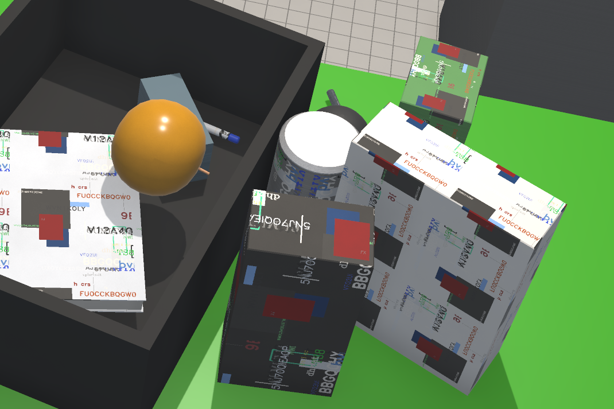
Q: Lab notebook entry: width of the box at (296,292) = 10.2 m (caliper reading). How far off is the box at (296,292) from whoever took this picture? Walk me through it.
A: 10.2 m can't be right, so I'll go by the picture.
Physical size ≈ 10.2 cm
Edges: (232, 285), (362, 304)
Size in the image = sqrt((362 - 232)^2 + (304 - 285)^2) = 131 px
Focal length ≈ 1400 px
Depth = focal length * physical size / size in the image = 1400 * 10.2 / 131 = 109.0 cm
